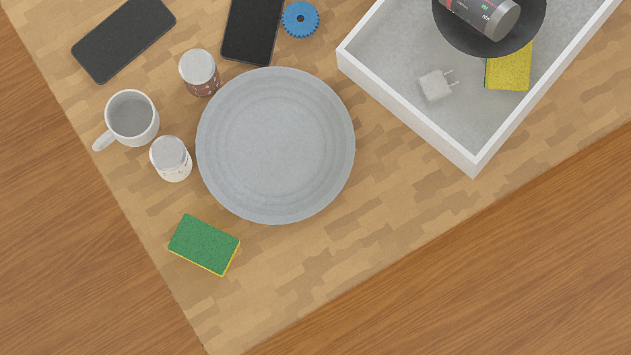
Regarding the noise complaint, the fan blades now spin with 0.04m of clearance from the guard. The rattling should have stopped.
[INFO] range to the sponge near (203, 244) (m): 4.31
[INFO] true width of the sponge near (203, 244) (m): 0.06
